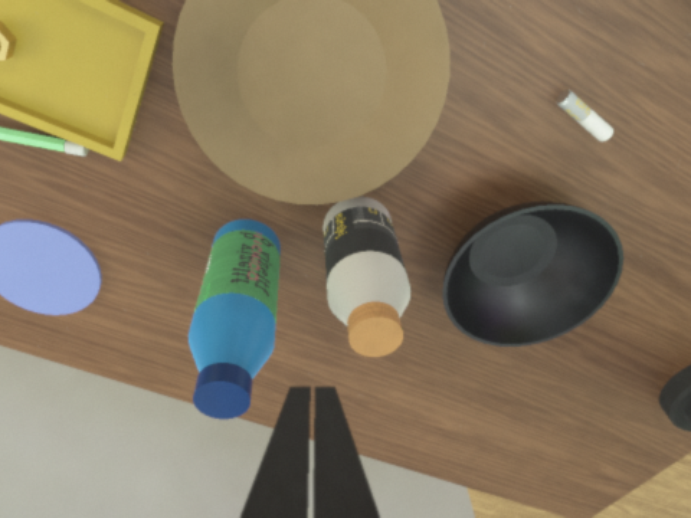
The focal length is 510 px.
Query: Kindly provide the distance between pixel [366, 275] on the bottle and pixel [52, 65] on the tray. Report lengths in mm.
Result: 225
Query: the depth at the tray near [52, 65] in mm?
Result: 295
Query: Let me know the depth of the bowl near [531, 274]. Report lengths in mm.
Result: 408
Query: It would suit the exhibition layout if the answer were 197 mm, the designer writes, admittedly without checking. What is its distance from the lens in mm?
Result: 408
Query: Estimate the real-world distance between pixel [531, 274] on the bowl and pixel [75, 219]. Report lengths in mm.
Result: 347
